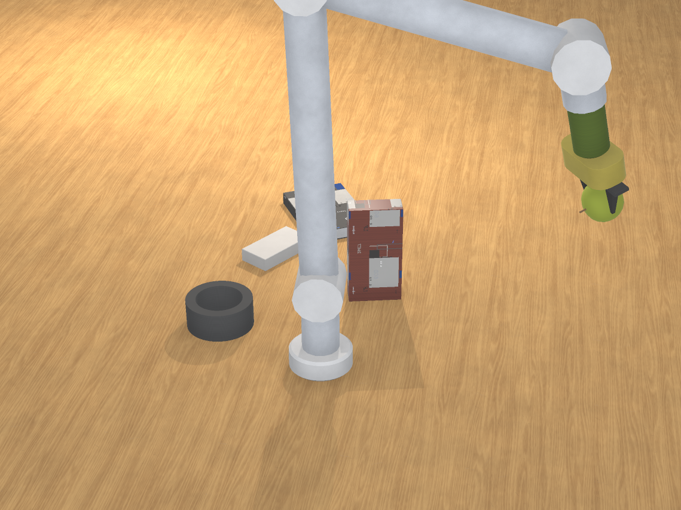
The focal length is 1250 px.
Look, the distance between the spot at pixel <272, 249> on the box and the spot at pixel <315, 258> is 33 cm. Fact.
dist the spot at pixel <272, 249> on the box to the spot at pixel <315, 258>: 33 cm
